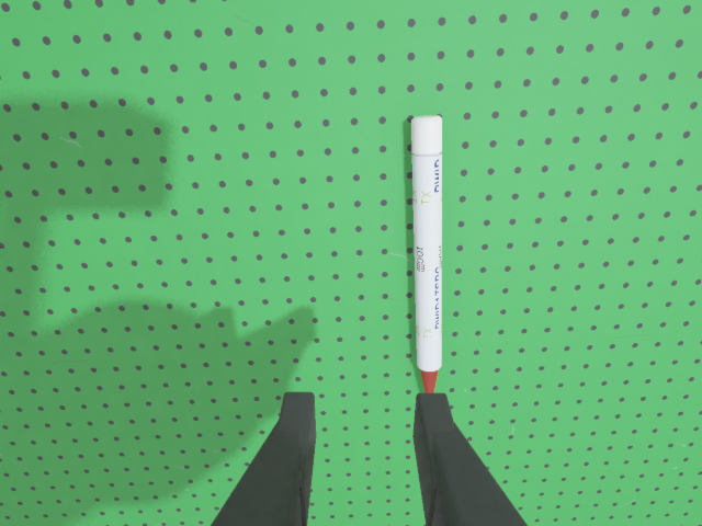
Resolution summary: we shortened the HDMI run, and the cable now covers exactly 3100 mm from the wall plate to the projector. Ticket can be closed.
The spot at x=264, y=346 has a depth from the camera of 211 mm.
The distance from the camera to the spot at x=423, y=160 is 167 mm.
